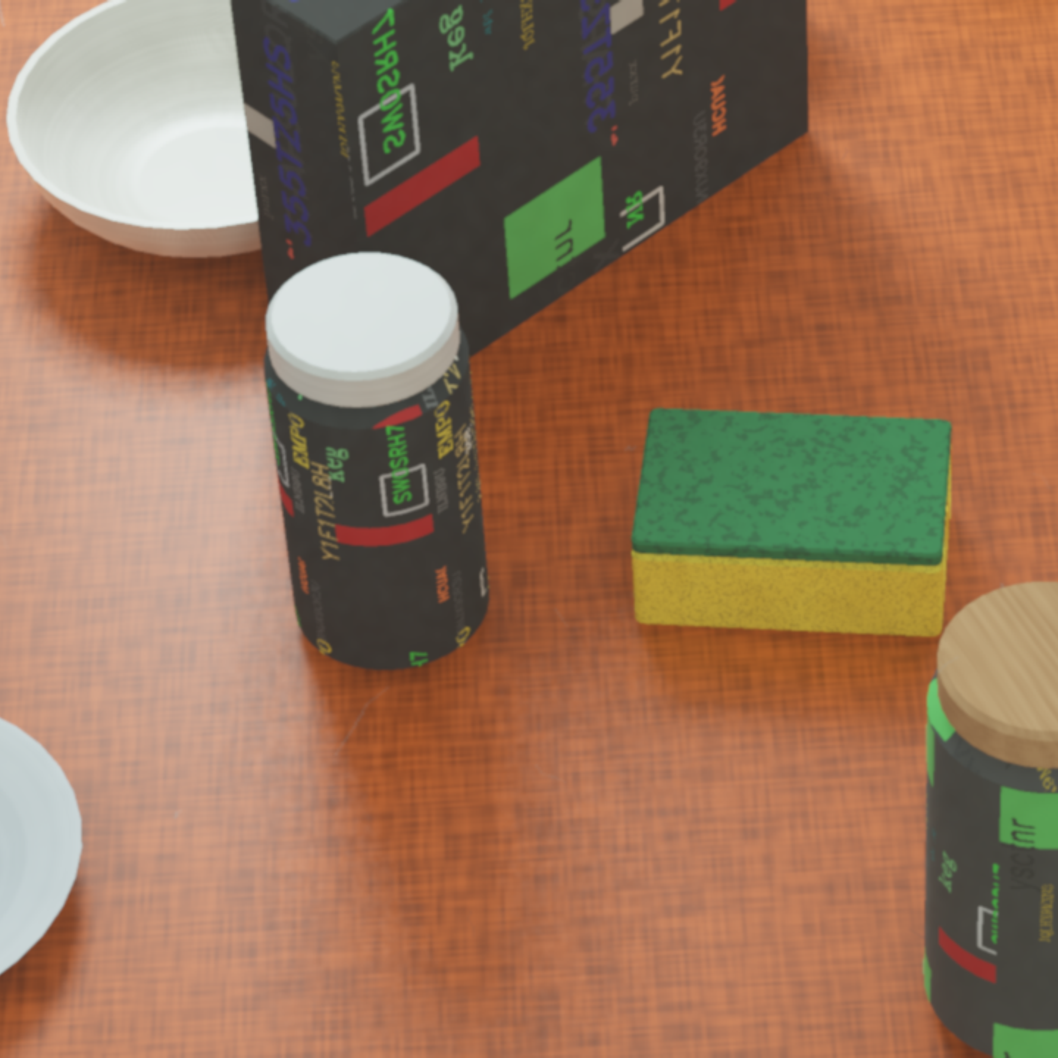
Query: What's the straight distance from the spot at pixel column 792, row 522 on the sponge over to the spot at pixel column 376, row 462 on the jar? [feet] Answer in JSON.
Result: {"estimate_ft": 0.5}
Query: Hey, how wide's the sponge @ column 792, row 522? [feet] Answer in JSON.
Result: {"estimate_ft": 0.3}
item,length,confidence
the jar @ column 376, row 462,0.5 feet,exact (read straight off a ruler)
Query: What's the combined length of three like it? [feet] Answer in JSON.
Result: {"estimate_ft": 1.5}
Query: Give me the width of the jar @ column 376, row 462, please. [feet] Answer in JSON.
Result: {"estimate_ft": 0.2}
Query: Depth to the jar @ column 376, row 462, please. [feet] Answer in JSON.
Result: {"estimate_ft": 4.9}
